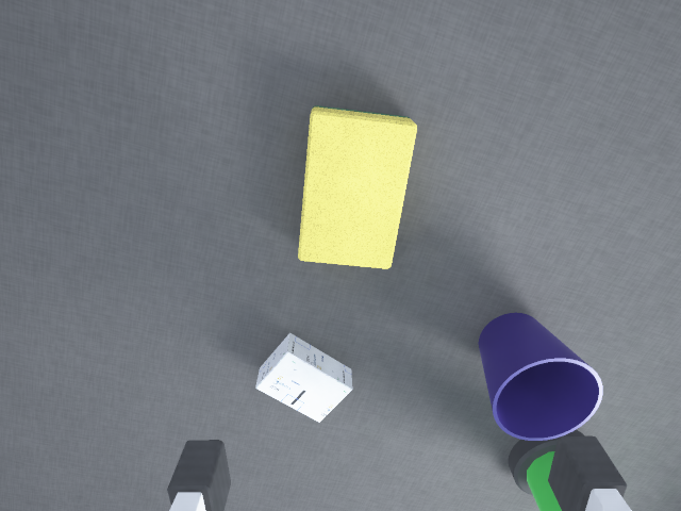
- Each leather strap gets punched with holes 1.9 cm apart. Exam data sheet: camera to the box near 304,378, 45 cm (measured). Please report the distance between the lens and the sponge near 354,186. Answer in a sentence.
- That's 36.5 cm.
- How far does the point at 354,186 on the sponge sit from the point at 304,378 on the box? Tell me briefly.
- 20.4 cm
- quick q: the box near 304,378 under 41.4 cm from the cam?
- Nope.
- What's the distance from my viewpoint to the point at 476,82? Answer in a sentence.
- That's 36.2 cm.
